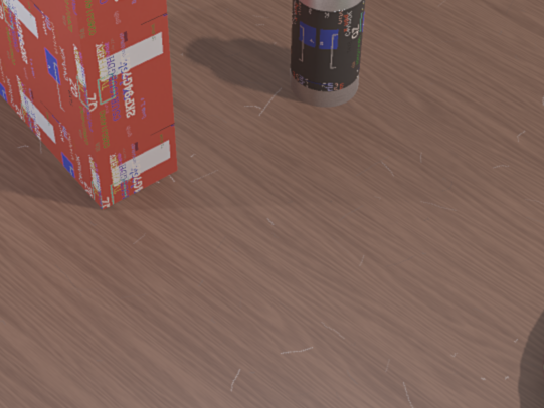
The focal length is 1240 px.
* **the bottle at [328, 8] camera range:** 81.4cm
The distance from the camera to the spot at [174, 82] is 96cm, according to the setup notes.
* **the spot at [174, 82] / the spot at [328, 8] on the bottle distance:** 15.2cm
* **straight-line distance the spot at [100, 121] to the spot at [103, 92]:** 2.3cm
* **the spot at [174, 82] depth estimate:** 96cm
